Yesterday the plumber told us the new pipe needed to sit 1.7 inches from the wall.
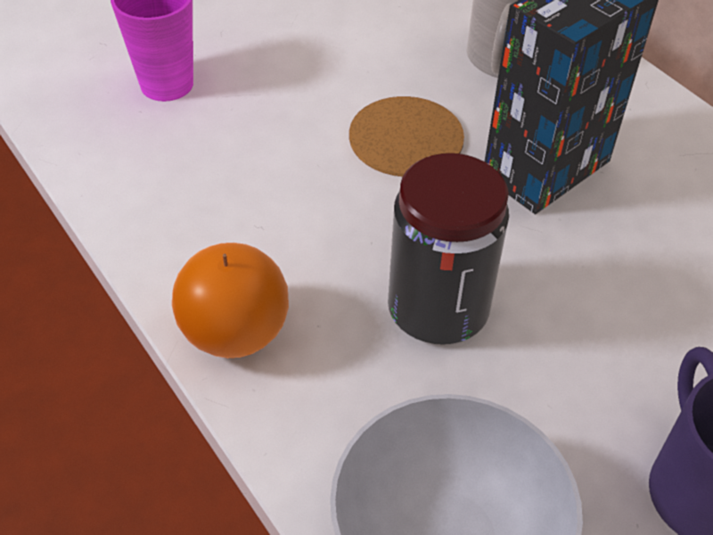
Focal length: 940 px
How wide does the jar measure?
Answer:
I'd put it at 3 inches.
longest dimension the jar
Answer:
5 inches.
